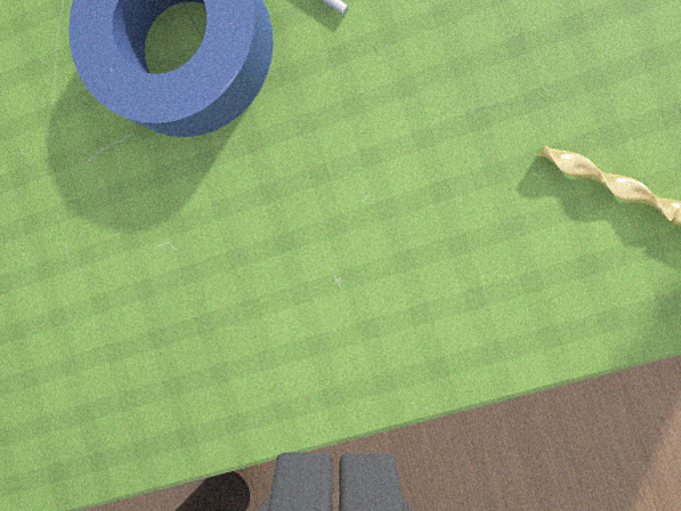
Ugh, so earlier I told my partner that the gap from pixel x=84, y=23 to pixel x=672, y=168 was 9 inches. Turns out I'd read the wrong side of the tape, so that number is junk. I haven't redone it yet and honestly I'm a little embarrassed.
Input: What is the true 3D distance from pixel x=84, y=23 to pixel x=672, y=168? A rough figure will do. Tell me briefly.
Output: Estimated: 7 inches.
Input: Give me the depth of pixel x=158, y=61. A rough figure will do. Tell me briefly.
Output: Pixel x=158, y=61 sits about 7 inches away.
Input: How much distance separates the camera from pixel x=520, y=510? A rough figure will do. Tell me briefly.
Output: Roughly 32 inches from the viewpoint.
